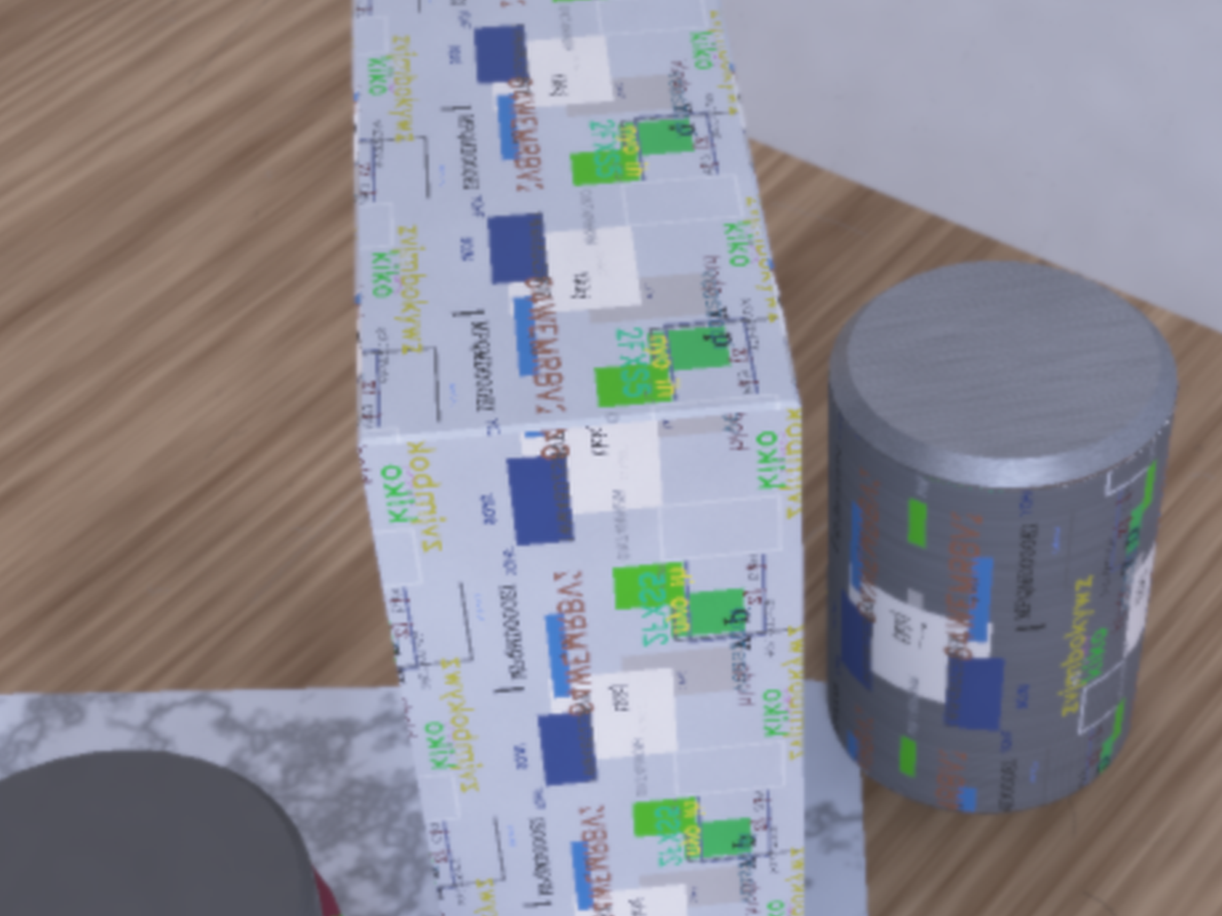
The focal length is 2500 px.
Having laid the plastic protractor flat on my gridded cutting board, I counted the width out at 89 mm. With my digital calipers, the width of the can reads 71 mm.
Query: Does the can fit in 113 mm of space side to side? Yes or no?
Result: yes
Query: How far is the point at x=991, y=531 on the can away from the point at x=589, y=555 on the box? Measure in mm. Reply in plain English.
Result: Going straight from the point at x=991, y=531 on the can to the point at x=589, y=555 on the box covers 160 mm.
